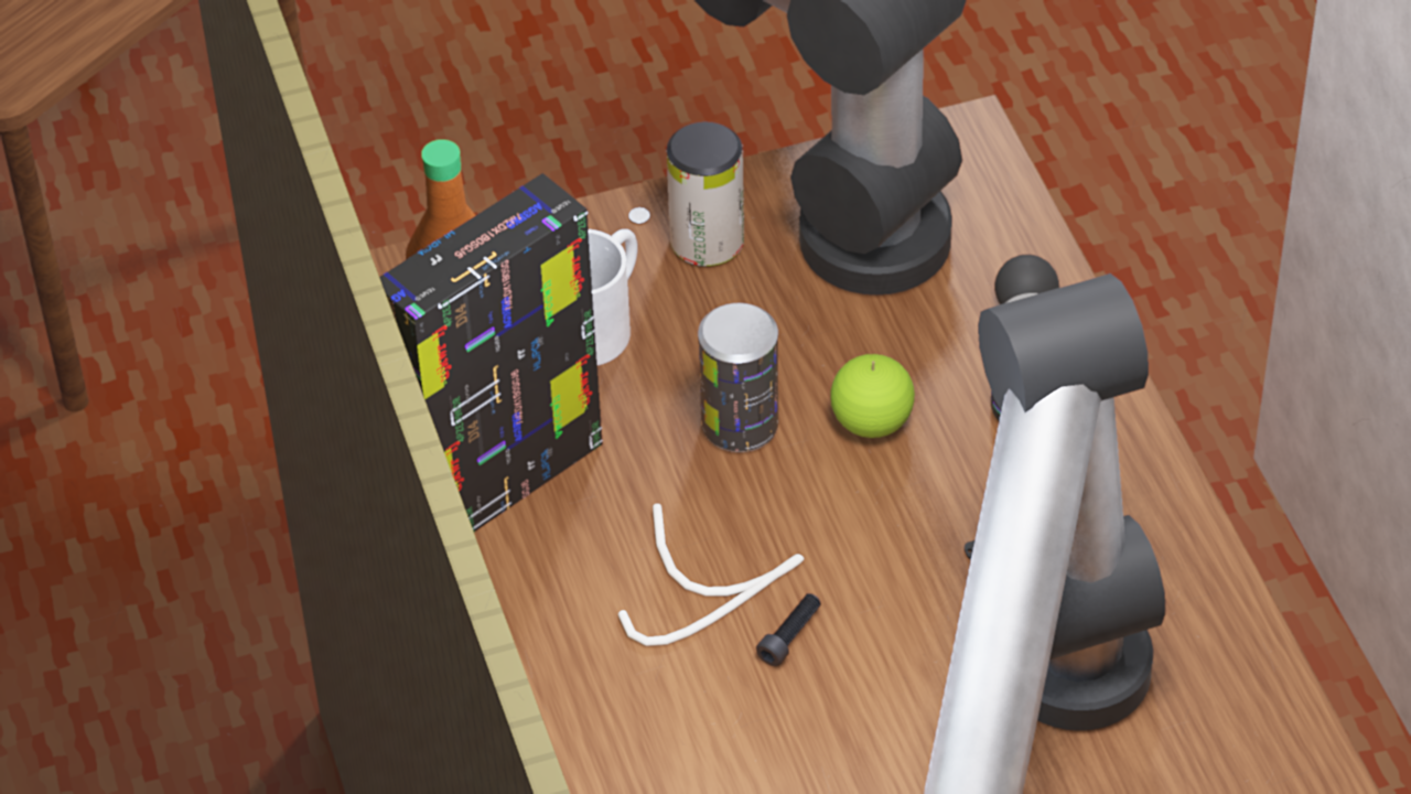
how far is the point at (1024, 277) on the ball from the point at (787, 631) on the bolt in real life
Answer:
1.4 ft
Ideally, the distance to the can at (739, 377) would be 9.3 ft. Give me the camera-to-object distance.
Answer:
9.9 ft
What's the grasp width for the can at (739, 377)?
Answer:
0.2 ft
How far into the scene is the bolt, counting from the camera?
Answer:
9.7 ft
